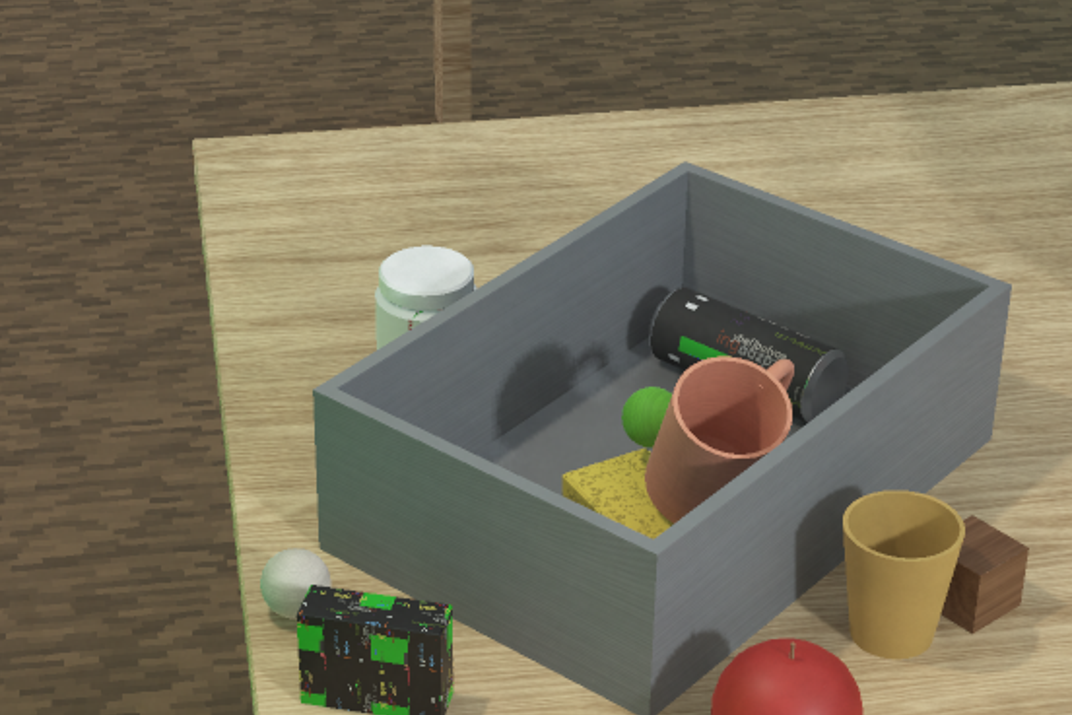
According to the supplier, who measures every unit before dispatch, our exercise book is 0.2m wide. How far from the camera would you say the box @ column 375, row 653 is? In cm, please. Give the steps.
True size ≈ 9.0 cm
Edge pixels: (297, 643), (451, 665)
Size in pixels = sqrt((451 - 297)^2 + (665 - 643)^2) = 156 px
Focal length ≈ 2660 px
Distance from the camera = focal length * true size / size in pixels = 2660 * 9.0 / 156 = 153.5 cm
